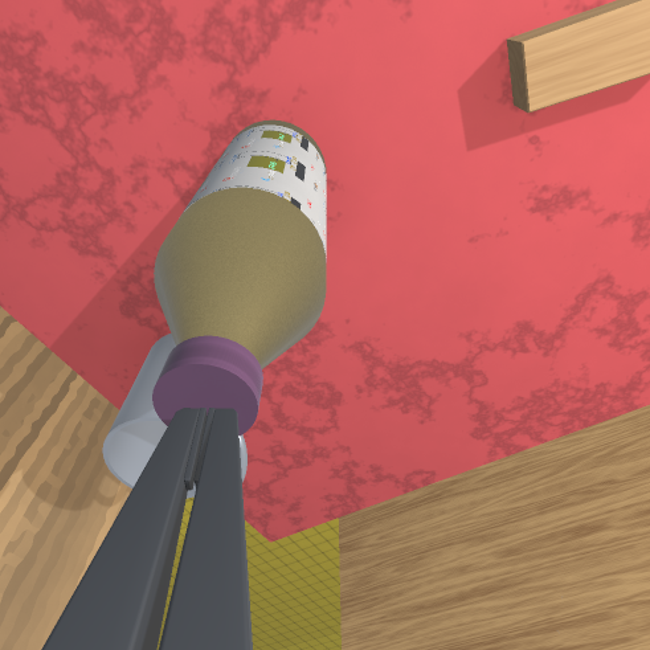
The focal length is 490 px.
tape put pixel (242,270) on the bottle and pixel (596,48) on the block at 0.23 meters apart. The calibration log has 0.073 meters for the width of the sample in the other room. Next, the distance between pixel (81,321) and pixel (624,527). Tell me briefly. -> I get 0.576 meters.
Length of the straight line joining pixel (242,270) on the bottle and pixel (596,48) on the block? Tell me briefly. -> Straight line: 0.23 meters.
